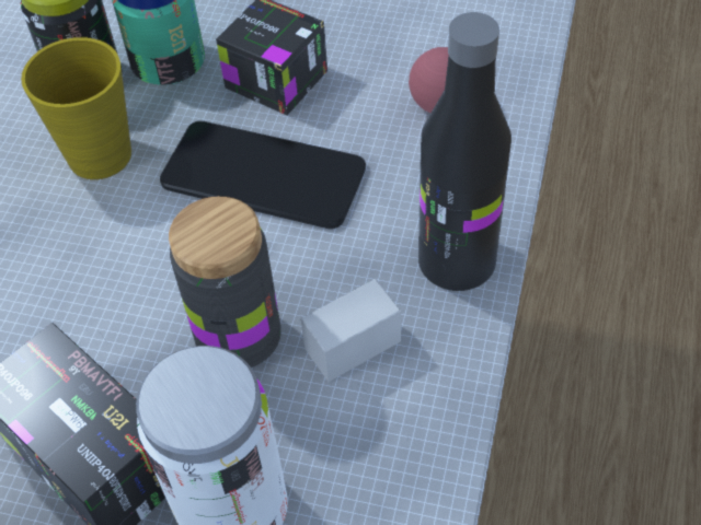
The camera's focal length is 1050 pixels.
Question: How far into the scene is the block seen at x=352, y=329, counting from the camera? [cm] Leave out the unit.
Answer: 72.5

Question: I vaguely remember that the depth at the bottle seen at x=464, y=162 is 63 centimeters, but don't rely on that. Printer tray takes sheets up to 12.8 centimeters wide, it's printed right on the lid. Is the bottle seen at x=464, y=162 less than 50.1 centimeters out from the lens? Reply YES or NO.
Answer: NO

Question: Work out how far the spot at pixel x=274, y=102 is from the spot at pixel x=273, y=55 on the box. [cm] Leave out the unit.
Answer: 4.9

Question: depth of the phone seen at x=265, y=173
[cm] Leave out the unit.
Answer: 85.8

